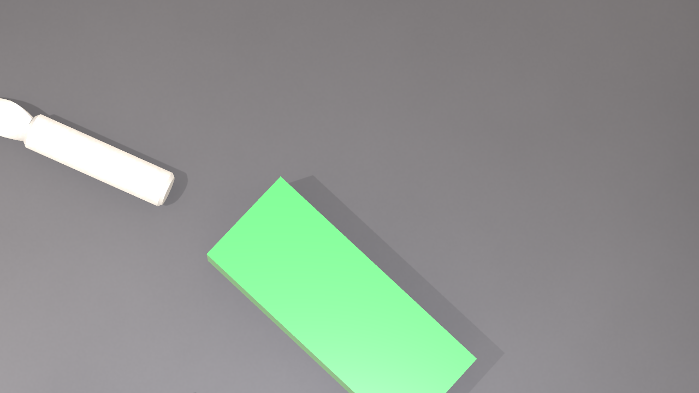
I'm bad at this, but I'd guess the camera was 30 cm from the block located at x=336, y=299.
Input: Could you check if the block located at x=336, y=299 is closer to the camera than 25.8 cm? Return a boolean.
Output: False
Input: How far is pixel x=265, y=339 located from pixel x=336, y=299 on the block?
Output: ~2.5 cm
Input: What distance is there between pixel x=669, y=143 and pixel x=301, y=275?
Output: approx 10.3 cm
